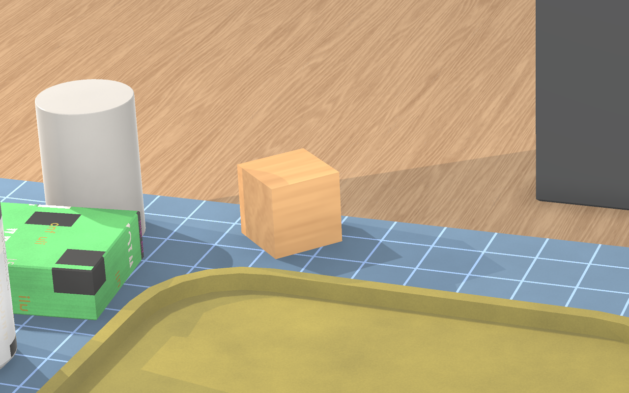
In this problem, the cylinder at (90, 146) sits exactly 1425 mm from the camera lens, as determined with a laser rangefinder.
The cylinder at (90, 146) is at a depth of 1425 mm.
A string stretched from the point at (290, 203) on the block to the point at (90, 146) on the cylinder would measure 144 mm.
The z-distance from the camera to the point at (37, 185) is 1575 mm.
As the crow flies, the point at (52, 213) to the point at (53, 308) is 94 mm.
